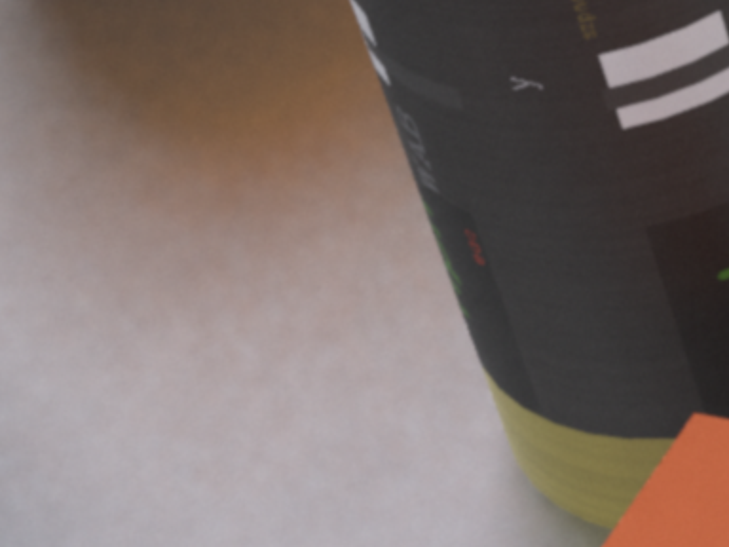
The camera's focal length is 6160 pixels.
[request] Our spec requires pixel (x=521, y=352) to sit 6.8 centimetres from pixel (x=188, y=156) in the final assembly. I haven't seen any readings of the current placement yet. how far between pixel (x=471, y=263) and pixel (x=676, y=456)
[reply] My estimate is 3.6 centimetres.
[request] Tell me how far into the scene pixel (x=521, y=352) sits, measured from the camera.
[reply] Estimated at 66.2 centimetres.
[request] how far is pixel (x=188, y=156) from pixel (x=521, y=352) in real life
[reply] 9.5 centimetres or so.
